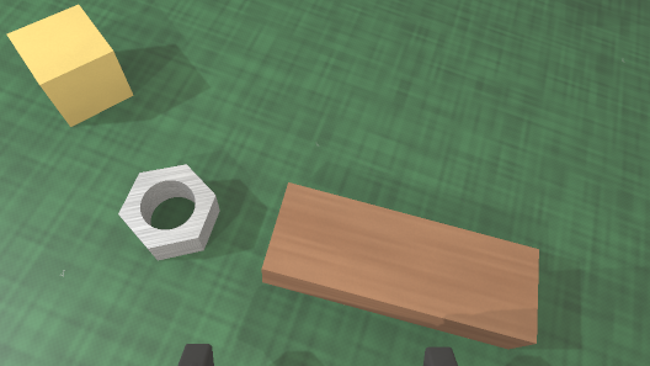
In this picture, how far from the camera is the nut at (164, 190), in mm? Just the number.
186
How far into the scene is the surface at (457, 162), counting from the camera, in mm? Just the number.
218
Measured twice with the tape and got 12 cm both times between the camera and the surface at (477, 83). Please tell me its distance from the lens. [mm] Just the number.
120
